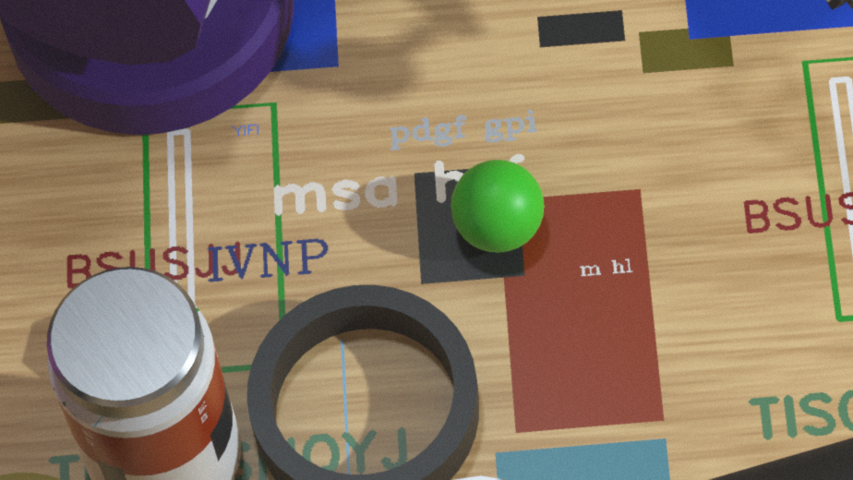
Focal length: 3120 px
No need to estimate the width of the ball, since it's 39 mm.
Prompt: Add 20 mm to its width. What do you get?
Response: 59 mm

